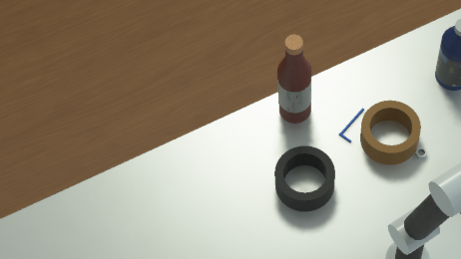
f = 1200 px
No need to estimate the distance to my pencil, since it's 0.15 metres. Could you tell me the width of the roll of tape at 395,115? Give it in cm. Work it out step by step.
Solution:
Distance ≈ 212.7 cm
Edges: (360, 132), (419, 132)
Apparent span = 419 - 360 = 59 px
Actual span = distance × apparent span / focal length = 212.7 × 59 / 1200 = 10.5 cm
